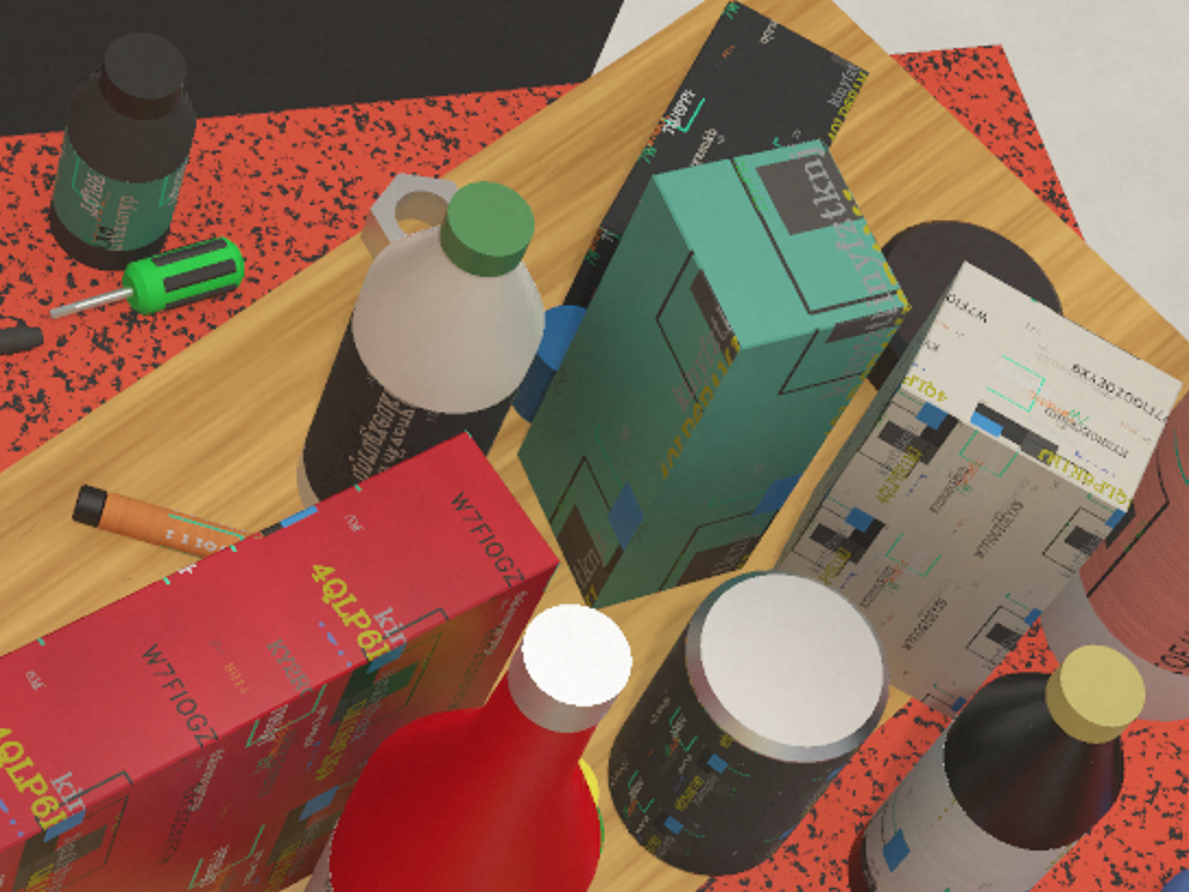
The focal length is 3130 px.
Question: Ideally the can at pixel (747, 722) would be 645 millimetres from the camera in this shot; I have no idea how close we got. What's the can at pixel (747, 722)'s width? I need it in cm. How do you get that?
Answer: Distance ≈ 108.4 cm
Edges: (666, 660), (826, 788)
Size in pixels = √((826 − 666)² + (788 − 660)²) = 205 px
Physical size = distance × size in pixels / focal length = 108.4 × 205 / 3130 = 7.1 cm
